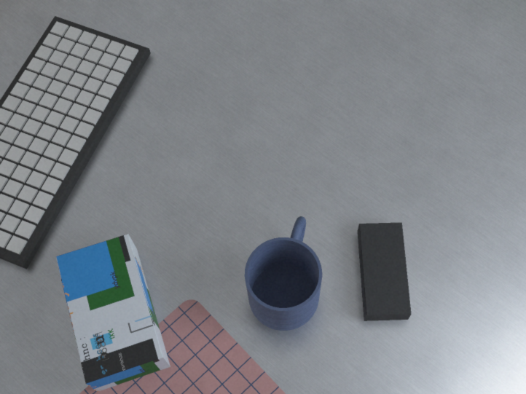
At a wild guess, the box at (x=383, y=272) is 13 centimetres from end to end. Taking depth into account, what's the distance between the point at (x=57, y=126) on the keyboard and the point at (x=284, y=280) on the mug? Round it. 32 centimetres
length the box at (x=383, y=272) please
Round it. 10 centimetres
